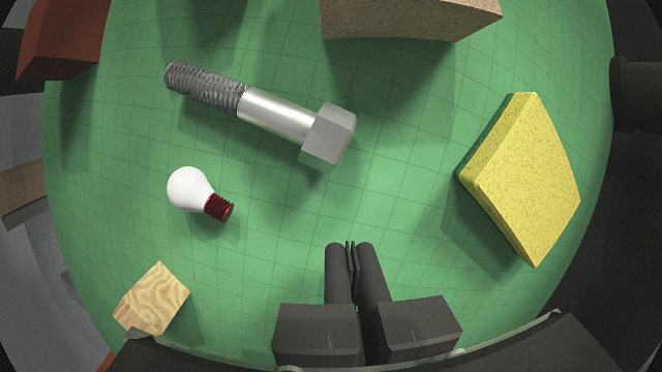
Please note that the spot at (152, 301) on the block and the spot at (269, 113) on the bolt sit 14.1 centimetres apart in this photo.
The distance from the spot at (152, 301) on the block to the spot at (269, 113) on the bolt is 14.1 centimetres.
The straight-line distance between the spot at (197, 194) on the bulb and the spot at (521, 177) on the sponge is 16.4 centimetres.
